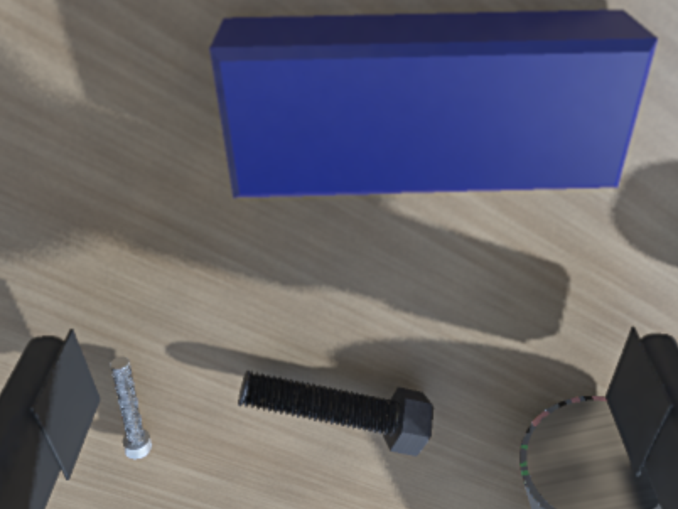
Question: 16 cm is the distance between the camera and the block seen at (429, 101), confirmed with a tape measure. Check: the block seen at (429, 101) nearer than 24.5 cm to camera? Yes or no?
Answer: Yes

